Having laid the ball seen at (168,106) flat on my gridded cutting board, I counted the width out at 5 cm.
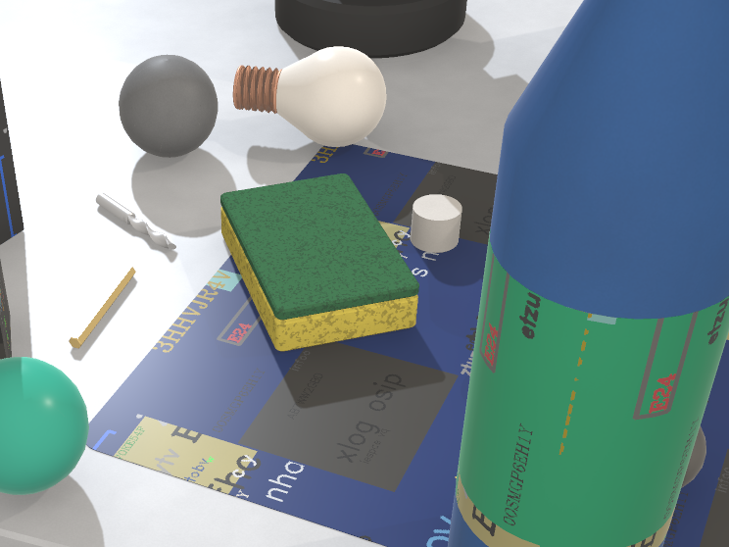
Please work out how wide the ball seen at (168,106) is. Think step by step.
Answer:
True size = 5.0 cm (given)
No estimate is needed, so the answer is 5.0 cm.
